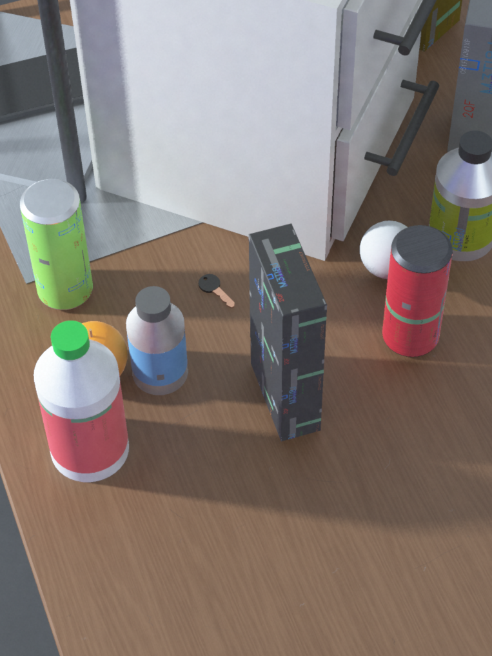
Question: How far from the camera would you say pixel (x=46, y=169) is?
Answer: 153 cm.

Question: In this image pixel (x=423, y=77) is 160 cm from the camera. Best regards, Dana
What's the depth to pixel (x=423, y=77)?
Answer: 160 cm.

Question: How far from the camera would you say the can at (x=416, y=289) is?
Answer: 130 cm.

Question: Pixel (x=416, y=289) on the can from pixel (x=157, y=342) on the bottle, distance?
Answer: 23 cm.

